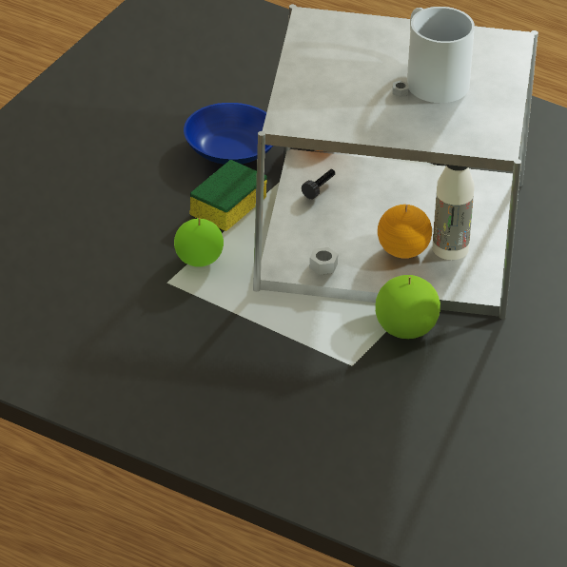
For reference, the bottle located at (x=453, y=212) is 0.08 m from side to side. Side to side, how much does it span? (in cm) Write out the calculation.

Actual size: about 8.0 cm (as stated)
No estimate is needed, so the answer is 8.0 cm.
